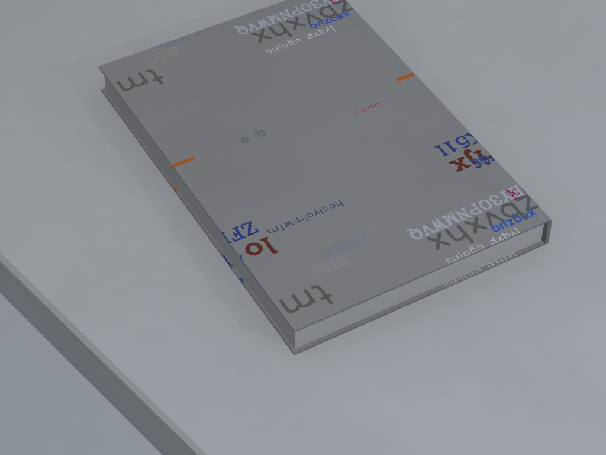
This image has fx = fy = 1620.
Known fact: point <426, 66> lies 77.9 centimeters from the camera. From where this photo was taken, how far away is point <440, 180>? 70.3 centimeters
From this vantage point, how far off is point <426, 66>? 77.9 centimeters
